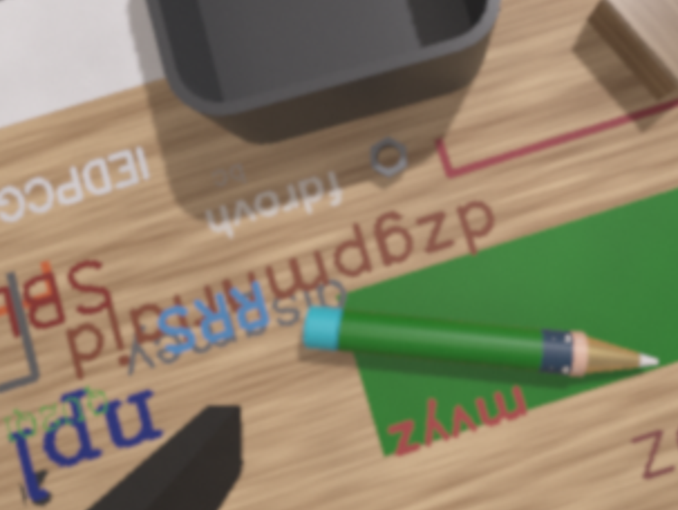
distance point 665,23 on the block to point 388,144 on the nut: 10.5 cm
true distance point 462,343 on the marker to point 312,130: 9.4 cm
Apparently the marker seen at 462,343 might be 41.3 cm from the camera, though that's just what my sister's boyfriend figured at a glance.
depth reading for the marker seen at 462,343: 19.8 cm
